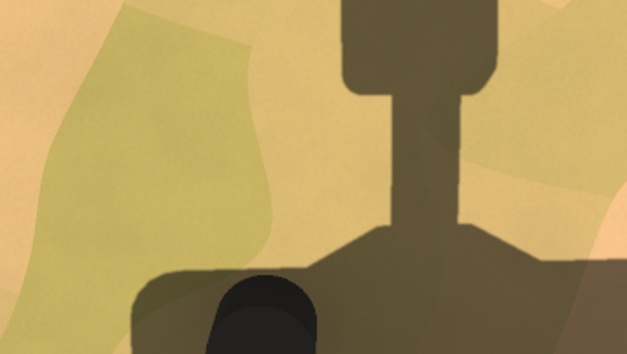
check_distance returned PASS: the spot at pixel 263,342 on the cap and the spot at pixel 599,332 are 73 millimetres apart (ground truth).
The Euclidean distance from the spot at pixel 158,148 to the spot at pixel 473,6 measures 70 millimetres.
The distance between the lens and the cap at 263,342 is 216 millimetres.
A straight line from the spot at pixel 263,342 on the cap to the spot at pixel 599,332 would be 73 millimetres long.
